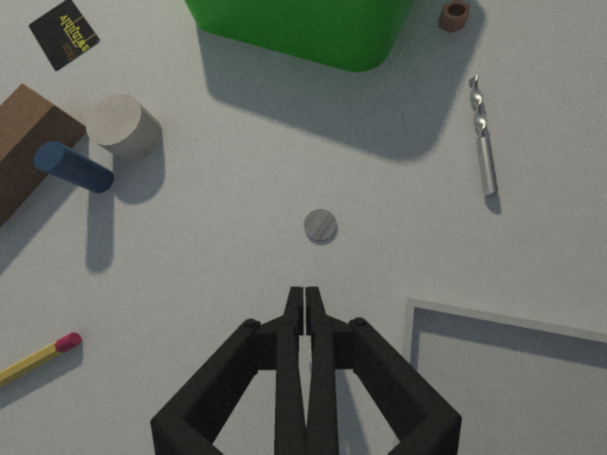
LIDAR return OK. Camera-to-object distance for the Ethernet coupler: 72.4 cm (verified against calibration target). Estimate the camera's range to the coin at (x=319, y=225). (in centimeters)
18 cm
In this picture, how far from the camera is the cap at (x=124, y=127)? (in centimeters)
19.4 cm
